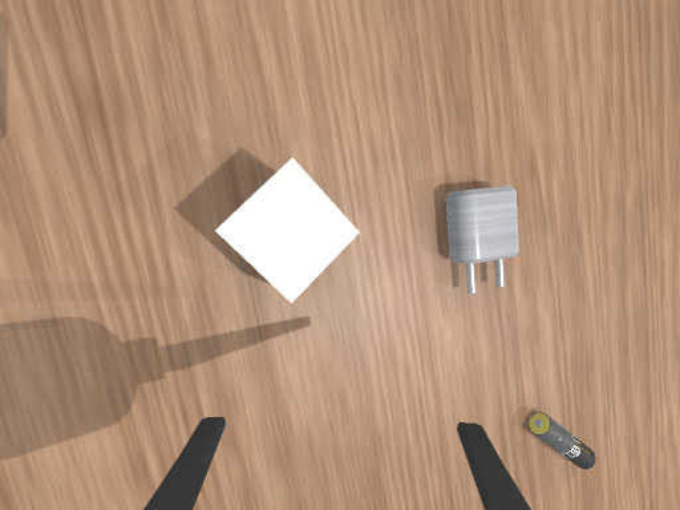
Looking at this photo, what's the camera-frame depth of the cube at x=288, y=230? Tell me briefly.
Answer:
I'd estimate 132 millimeters.
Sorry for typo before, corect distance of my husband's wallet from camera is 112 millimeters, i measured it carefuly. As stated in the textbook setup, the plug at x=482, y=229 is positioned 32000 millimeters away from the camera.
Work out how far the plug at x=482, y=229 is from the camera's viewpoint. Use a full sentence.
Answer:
I think there's been a mix-up: it looks like 180 millimeters, not 32000 millimeters.
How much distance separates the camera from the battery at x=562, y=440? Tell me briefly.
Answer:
Estimated at 218 millimeters.
